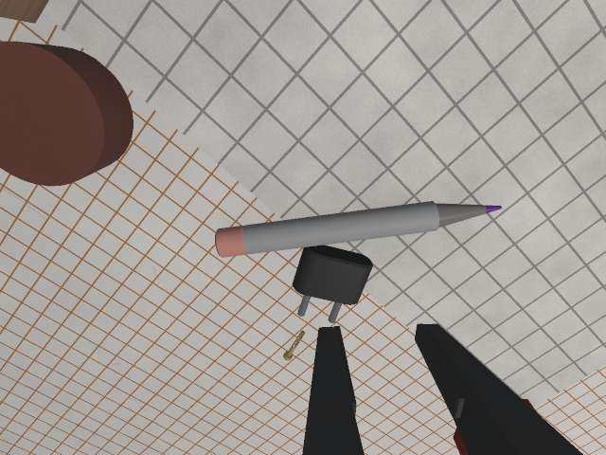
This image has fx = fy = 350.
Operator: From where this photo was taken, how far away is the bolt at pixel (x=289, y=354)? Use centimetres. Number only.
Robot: 22.6
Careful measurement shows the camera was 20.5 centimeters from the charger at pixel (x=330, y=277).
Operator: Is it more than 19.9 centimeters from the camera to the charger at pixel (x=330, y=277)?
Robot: Yes.
